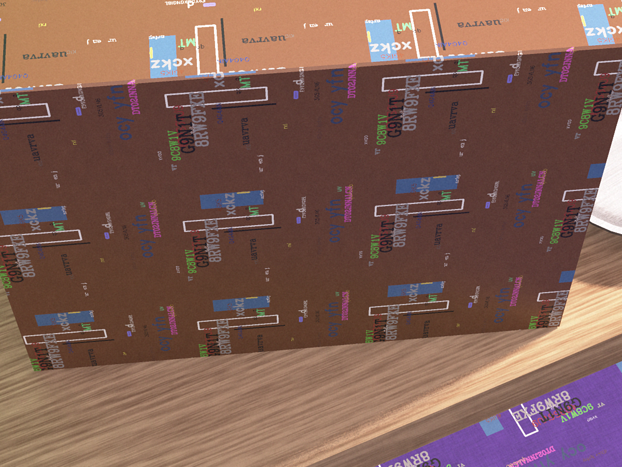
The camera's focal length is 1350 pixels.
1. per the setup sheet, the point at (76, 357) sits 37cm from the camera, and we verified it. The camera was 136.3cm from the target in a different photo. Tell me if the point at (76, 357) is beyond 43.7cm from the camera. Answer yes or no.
no
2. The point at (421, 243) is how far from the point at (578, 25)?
7.5cm
